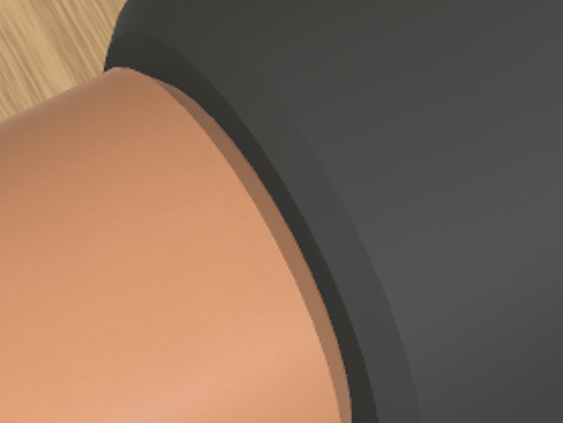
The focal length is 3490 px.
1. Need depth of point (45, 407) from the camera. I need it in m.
It's 0.36 m away.
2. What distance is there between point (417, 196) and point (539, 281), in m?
~0.02 m
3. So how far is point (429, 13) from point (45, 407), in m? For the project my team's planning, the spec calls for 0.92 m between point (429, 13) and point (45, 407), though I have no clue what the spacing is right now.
About 0.06 m.
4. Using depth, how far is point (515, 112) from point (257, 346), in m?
Estimated: 0.04 m.
